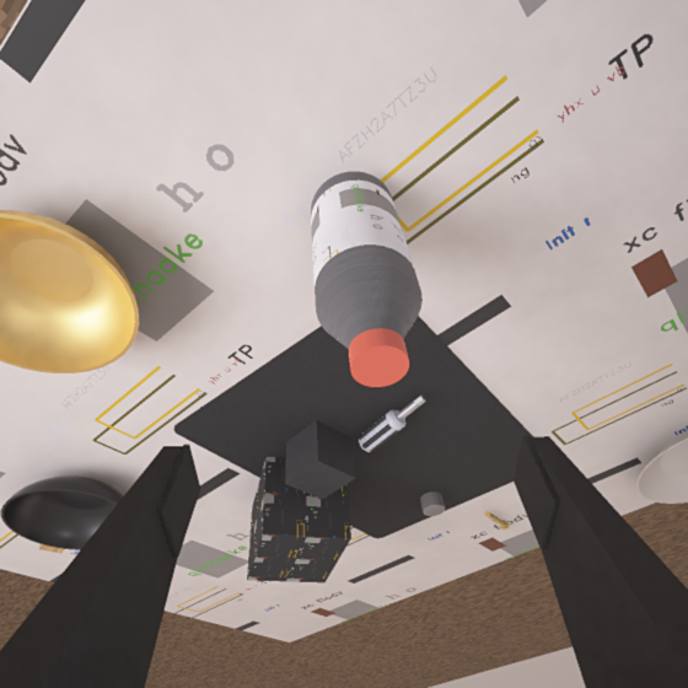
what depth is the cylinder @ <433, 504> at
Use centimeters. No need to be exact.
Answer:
64 cm
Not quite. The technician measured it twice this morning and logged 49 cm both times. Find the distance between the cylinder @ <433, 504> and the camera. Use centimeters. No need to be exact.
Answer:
49 cm
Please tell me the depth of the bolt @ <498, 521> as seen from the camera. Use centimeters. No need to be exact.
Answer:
54 cm
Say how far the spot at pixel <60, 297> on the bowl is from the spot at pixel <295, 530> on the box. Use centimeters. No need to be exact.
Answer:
24 cm
